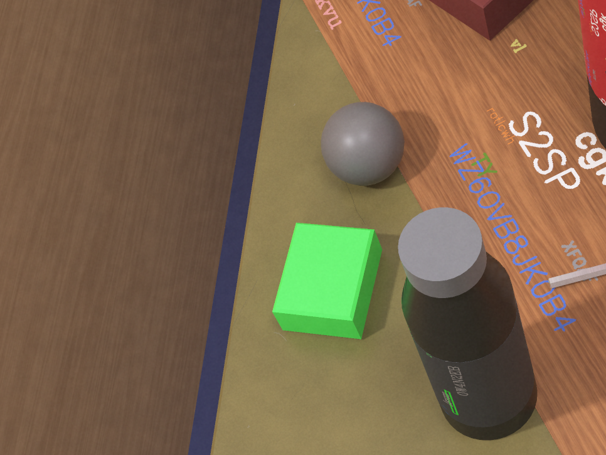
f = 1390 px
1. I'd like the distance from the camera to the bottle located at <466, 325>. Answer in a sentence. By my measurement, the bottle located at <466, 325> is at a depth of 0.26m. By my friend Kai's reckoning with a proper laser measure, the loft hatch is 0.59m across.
No need to estimate: it's 0.26m.
